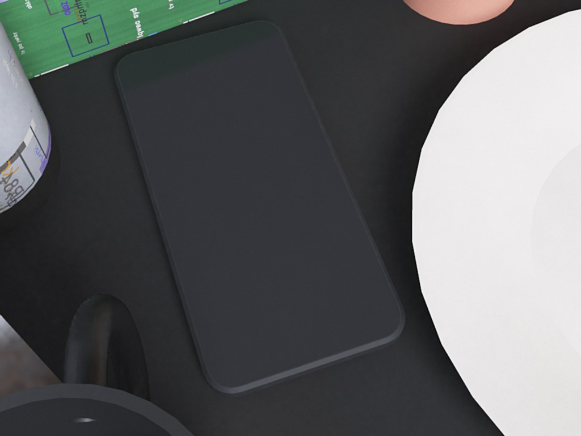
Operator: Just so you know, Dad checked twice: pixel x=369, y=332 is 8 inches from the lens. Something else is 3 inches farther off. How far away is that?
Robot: 11 inches
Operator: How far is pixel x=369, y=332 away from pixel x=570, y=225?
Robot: About 3 inches
